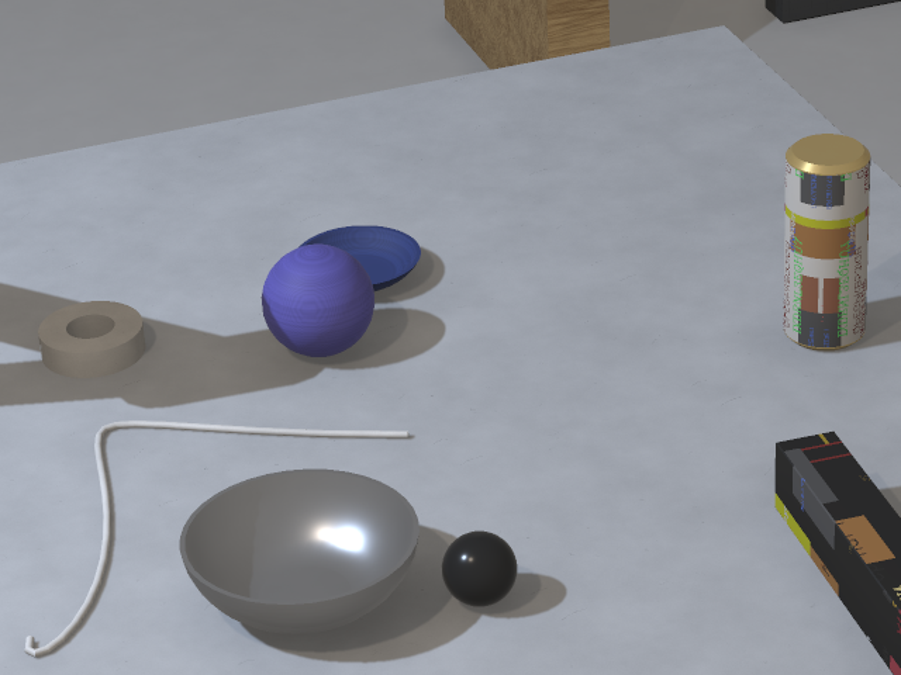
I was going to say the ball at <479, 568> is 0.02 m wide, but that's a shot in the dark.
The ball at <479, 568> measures 0.04 m across.
